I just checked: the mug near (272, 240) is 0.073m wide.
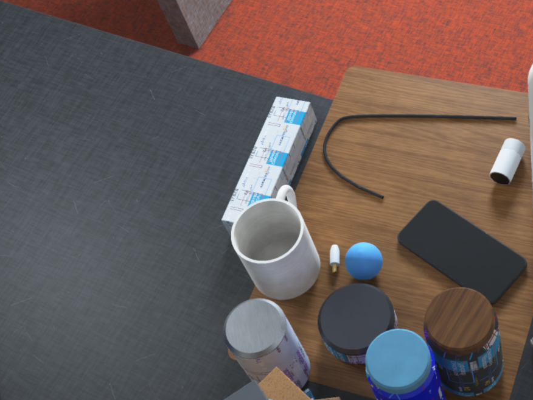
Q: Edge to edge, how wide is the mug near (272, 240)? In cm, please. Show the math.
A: Real size = 7.3 cm (as stated)
There's nothing to calculate: the width is 7.3 cm.
